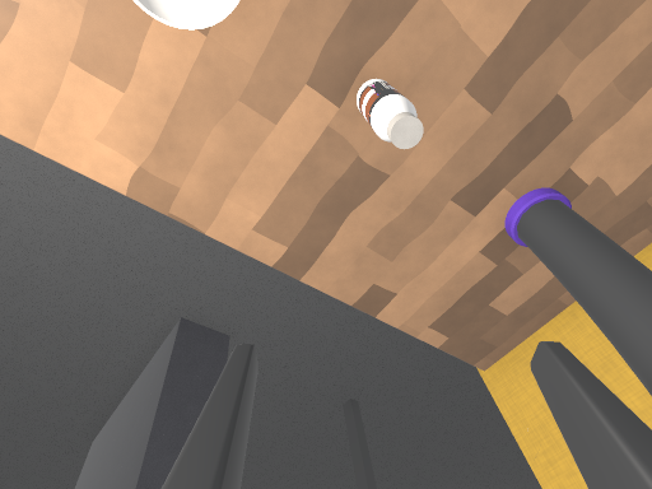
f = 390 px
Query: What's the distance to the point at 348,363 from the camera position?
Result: 165.1 cm
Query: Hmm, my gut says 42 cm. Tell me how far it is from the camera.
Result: 165.1 cm
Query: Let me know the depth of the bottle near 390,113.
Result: 35.4 cm
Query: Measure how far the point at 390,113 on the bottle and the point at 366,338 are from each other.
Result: 132.5 cm
